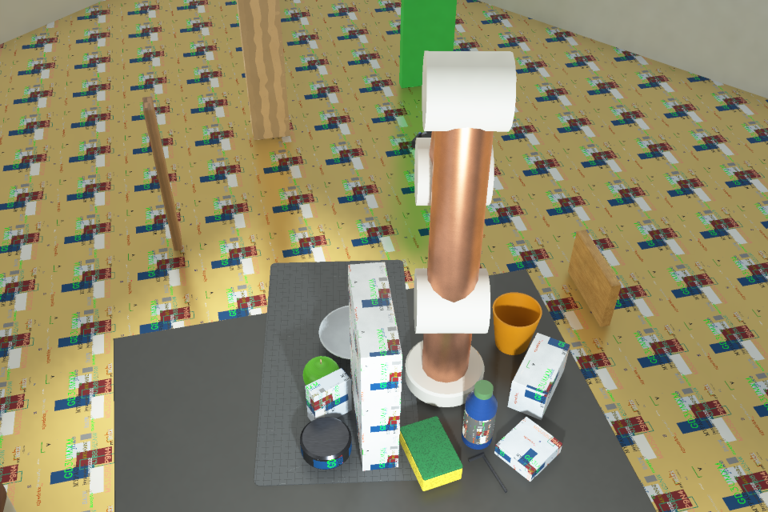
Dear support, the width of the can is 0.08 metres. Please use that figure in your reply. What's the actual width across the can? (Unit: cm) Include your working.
Physical size ≈ 8.0 cm, as given
No estimate is needed, so the answer is 8.0 cm.
